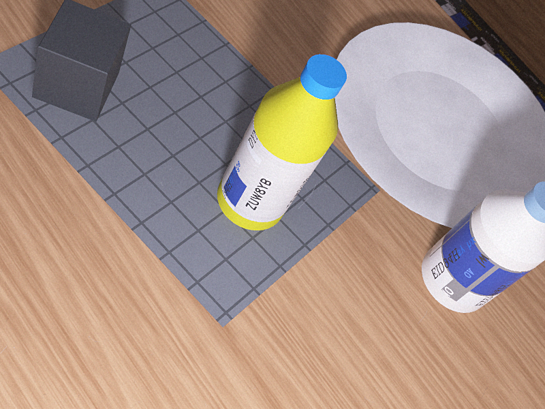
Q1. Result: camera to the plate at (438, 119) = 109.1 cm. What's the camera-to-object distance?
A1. 109.1 cm

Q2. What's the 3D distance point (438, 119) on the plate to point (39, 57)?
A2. 54.7 cm

